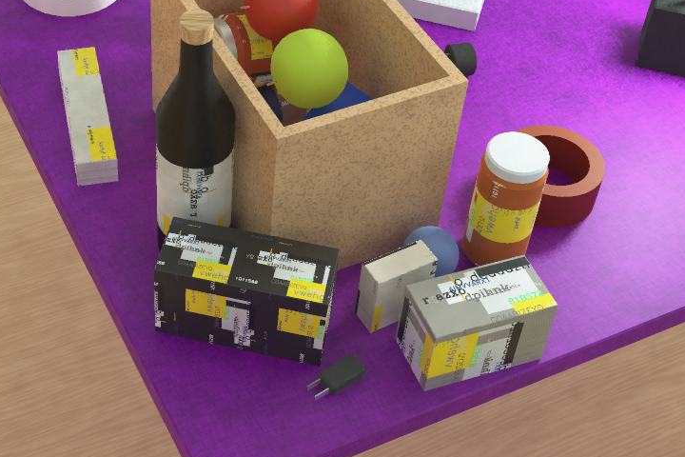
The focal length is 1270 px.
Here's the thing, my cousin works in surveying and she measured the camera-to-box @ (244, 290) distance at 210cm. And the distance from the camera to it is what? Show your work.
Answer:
Depth ~ 210.0 cm (as stated)
Answer: 210.0 cm
